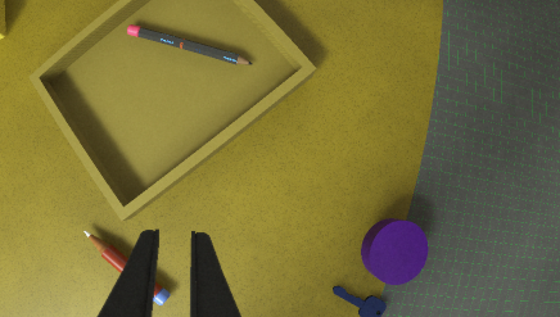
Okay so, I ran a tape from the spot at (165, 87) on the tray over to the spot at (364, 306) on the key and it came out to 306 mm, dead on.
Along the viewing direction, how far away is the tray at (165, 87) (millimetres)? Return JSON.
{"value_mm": 379}
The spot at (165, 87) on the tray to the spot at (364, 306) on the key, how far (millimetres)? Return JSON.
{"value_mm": 306}
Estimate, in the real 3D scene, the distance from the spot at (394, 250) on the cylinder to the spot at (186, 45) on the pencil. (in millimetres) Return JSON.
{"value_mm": 290}
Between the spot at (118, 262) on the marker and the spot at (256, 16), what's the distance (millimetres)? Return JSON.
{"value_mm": 282}
